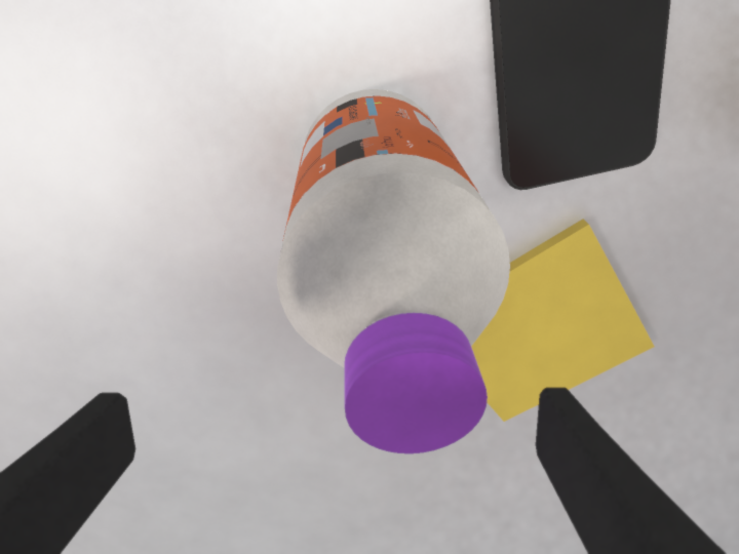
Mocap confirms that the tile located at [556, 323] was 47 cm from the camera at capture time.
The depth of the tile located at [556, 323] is 47 cm.
